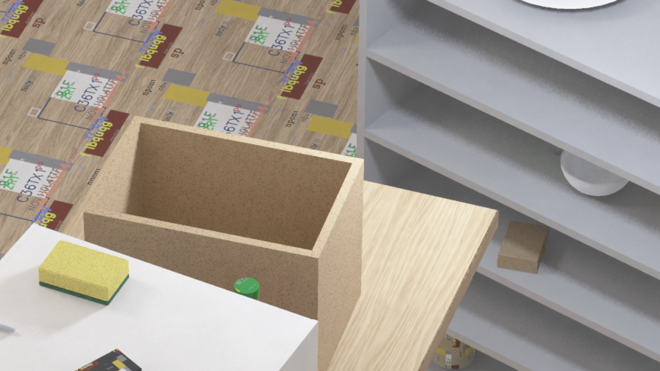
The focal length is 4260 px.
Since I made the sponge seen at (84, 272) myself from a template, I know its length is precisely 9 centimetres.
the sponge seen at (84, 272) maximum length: 9 centimetres
